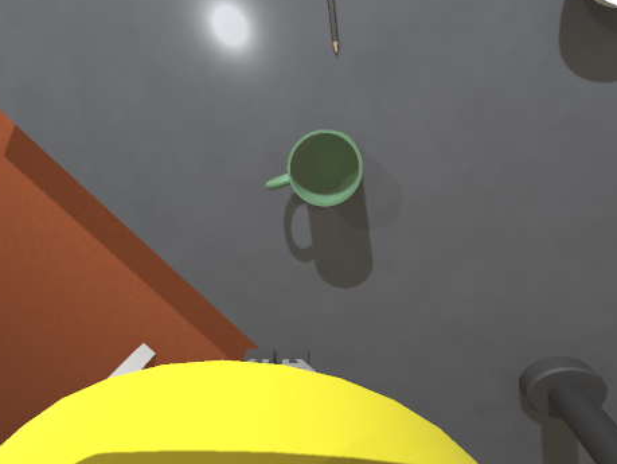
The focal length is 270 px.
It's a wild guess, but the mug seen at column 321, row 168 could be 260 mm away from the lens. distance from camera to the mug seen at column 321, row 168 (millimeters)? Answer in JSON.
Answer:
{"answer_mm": 327}
